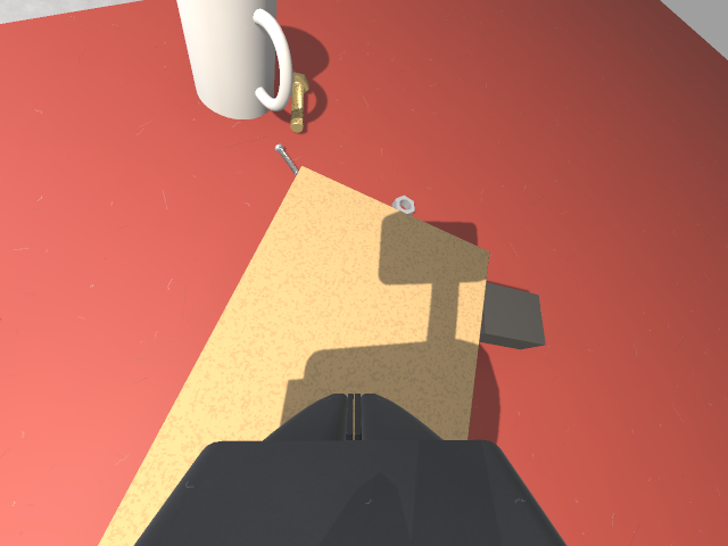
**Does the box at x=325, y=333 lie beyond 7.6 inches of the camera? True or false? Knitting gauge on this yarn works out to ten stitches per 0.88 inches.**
false

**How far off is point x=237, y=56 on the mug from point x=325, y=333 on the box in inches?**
8.9 inches

